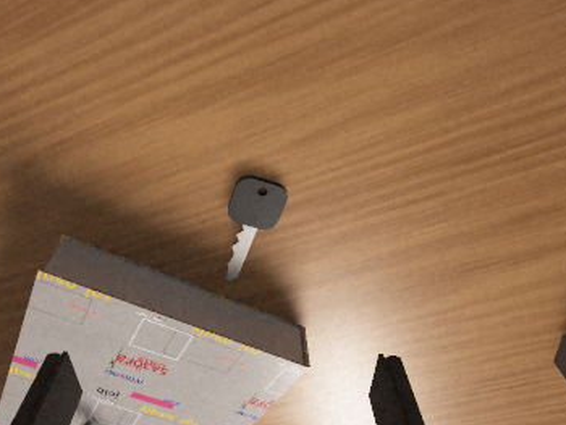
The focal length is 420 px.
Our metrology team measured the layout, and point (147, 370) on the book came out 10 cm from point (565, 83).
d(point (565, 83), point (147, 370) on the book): 10 cm
